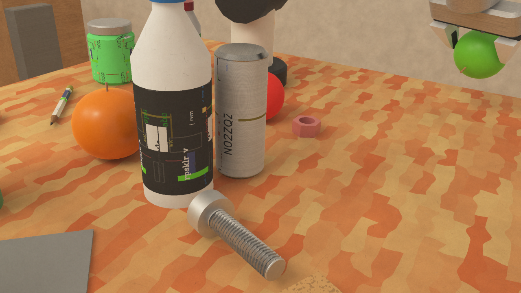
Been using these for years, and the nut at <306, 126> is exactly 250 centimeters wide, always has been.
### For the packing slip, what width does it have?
That 250 centimeters doesn't fit this picture. I'd estimate 3.6 centimeters.

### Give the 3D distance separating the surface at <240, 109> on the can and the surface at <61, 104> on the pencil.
Approximately 31.3 centimeters

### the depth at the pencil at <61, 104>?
Approximately 60.8 centimeters

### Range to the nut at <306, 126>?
Approximately 55.5 centimeters

